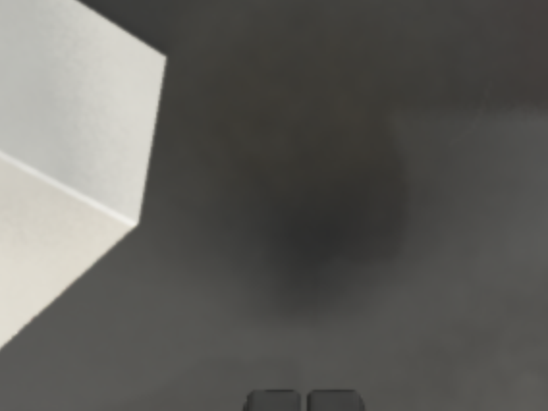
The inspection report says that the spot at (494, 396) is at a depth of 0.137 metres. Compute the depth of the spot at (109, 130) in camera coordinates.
The camera is 0.08 metres from the spot at (109, 130).
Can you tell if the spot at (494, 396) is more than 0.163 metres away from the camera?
Nope.
